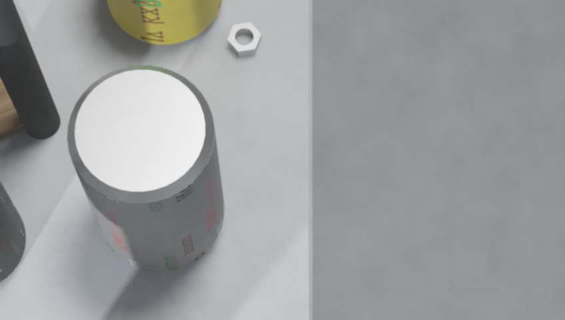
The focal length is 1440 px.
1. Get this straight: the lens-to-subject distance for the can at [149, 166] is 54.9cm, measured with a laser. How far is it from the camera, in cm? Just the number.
54.9
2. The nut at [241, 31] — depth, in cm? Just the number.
68
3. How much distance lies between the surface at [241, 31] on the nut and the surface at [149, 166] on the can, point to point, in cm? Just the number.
14.9
